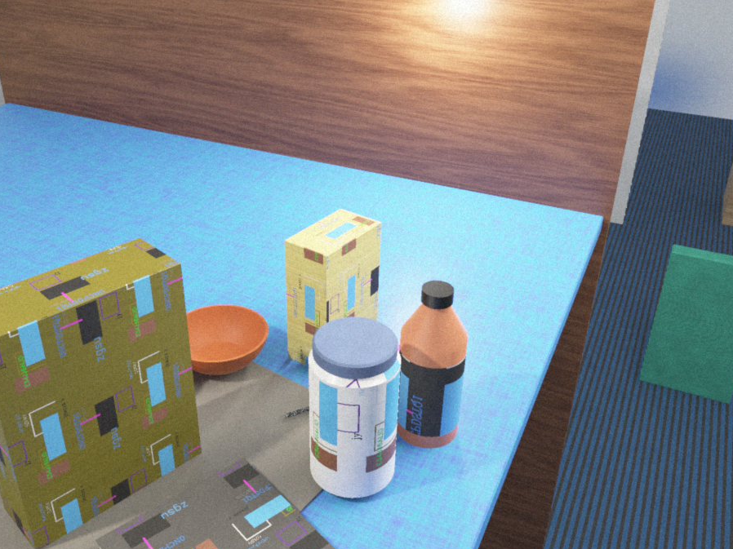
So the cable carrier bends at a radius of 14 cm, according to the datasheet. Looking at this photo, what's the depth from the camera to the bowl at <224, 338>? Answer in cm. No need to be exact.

88

